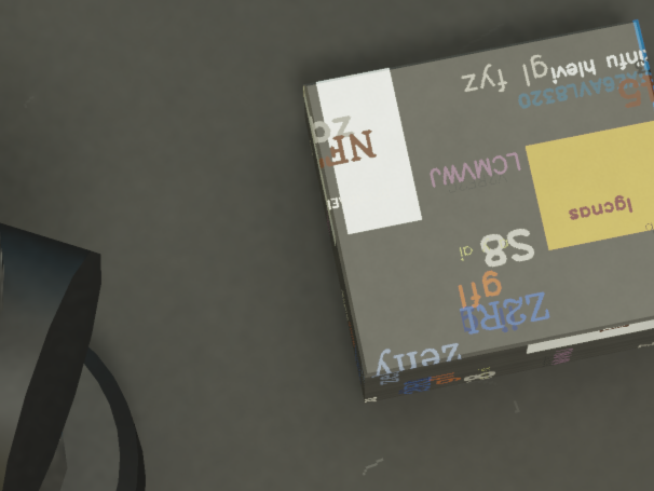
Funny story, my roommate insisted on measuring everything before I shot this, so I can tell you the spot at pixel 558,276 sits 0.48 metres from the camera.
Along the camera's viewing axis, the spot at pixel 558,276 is 0.48 metres out.
